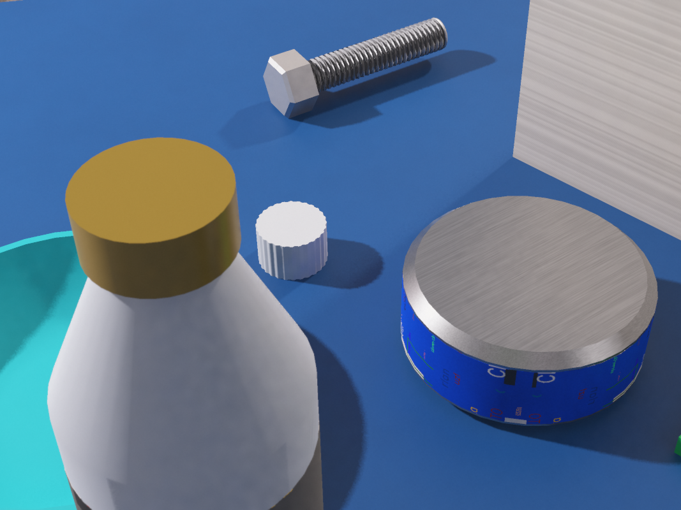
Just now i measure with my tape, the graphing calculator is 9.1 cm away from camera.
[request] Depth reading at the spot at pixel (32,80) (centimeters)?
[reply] 52.3
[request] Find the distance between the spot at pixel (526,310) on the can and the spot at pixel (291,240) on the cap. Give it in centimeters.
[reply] 9.8
